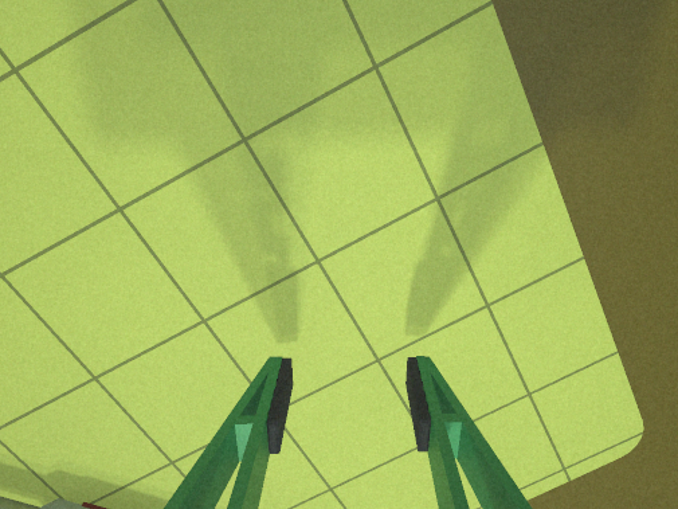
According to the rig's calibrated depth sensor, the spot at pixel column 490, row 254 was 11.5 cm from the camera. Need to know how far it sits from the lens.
11.5 cm

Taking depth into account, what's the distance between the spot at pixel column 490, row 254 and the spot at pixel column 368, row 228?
about 3.5 cm

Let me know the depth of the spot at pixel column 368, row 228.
about 11.2 cm

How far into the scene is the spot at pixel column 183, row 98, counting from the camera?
about 10 cm

